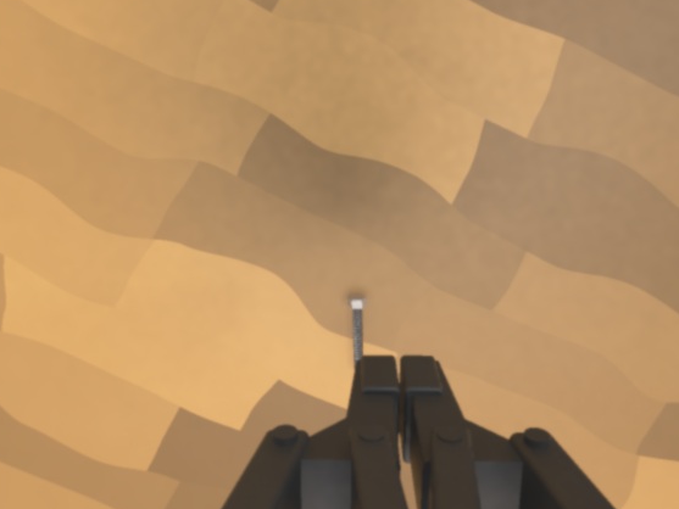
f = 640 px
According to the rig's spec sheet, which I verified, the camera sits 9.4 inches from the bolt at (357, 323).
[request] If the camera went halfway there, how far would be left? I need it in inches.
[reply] 4.7 inches
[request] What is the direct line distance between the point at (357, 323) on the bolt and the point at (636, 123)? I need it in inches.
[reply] 4.7 inches
